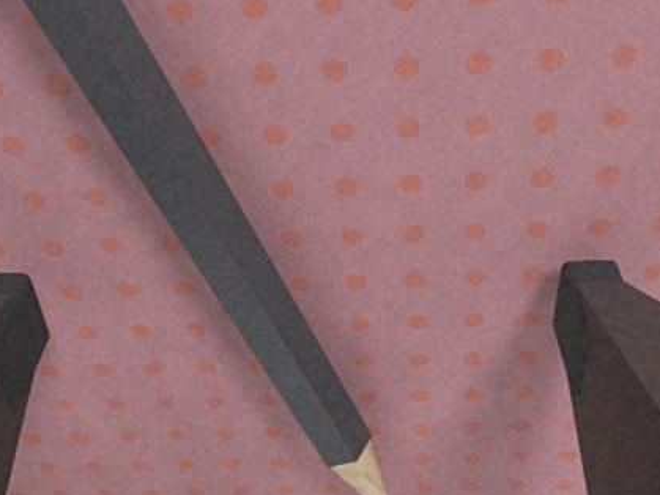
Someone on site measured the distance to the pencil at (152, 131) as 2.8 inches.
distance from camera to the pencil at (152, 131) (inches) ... 2.8
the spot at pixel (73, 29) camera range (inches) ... 2.6
